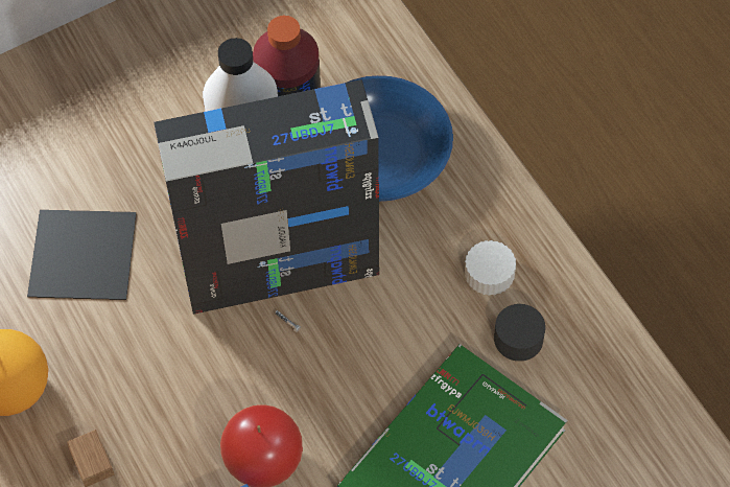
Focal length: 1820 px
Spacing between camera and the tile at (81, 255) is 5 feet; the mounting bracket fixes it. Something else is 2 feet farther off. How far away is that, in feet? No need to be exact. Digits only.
7
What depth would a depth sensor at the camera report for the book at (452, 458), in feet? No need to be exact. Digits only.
5
